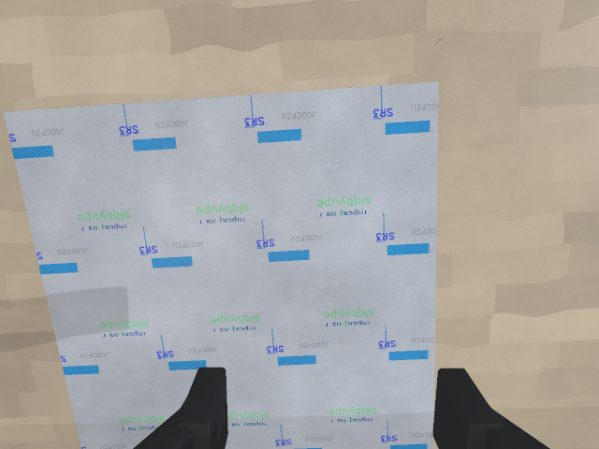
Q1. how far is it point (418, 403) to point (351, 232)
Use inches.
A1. 4.3 inches

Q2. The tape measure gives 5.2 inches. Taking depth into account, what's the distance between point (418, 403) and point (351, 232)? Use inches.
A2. 5.2 inches

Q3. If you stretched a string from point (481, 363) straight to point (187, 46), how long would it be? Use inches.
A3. 10.7 inches

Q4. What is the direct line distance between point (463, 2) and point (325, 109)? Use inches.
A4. 3.7 inches

